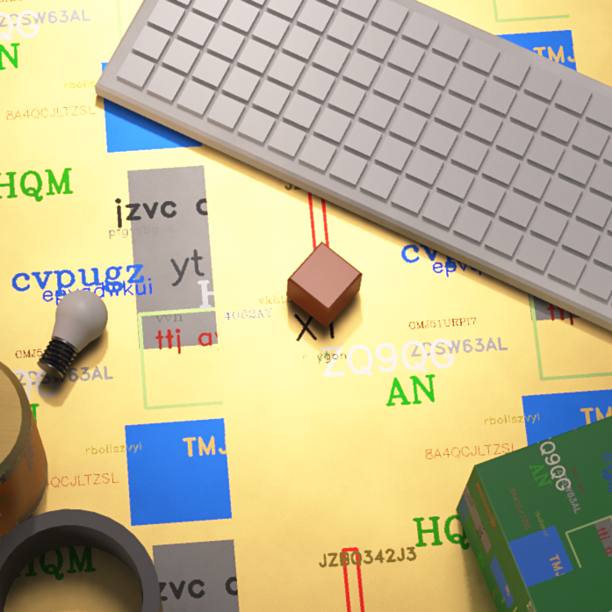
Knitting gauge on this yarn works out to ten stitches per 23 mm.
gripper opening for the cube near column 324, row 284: 33 mm
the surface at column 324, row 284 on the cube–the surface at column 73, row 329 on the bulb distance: 138 mm
